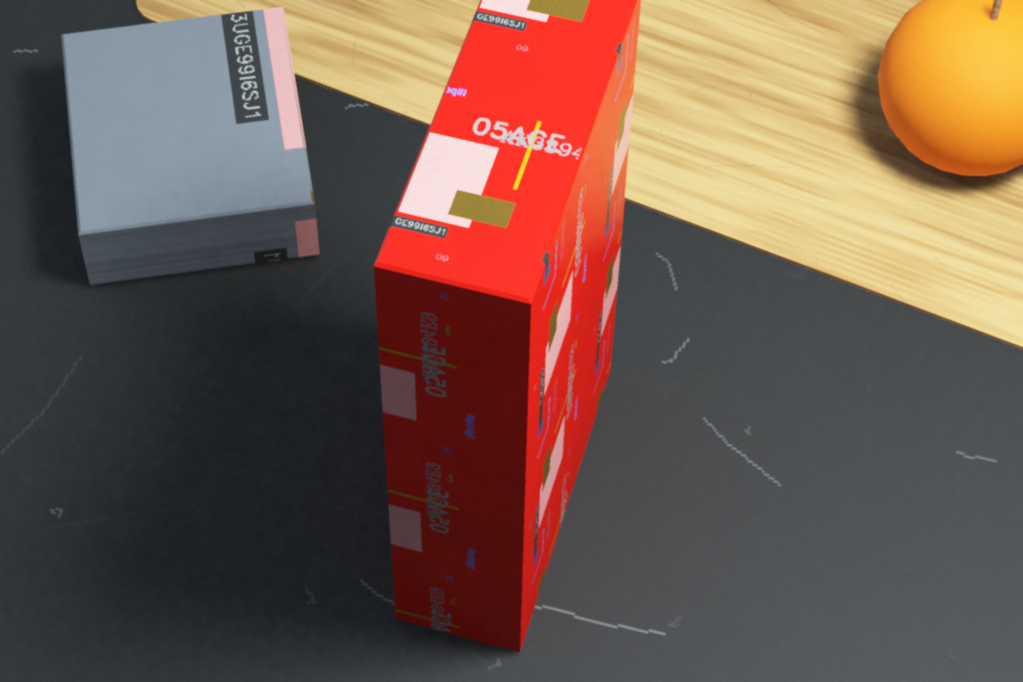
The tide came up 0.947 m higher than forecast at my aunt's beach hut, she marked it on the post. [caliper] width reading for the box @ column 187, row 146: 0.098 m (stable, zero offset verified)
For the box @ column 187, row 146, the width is 0.098 m.
